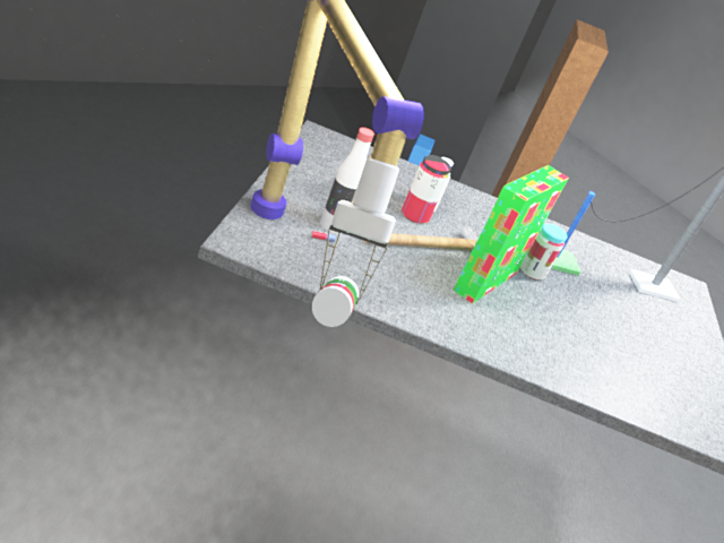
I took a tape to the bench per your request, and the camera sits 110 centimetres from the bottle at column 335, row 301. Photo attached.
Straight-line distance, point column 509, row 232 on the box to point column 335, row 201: 36.2 centimetres.
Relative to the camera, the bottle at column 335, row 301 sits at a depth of 110 centimetres.
